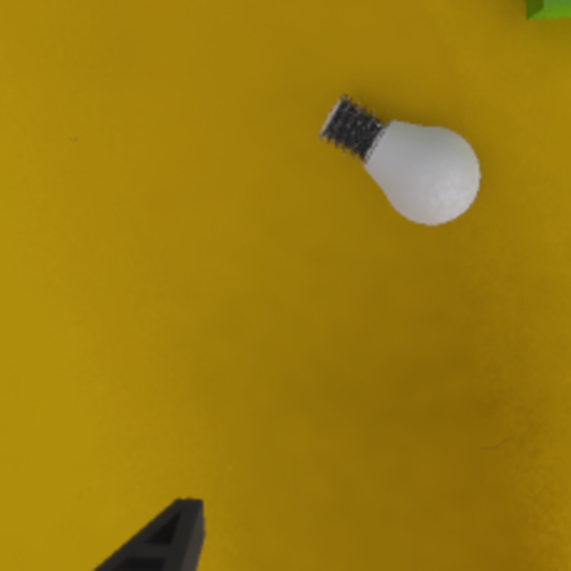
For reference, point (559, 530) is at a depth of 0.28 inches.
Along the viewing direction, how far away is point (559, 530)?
About 10.2 inches, going by the photo. Is 0.28 inches a typo?
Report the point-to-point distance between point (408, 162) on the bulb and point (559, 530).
~3.9 inches
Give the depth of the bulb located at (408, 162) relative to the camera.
I'd estimate 8.9 inches.
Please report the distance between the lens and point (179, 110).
Around 9.9 inches.
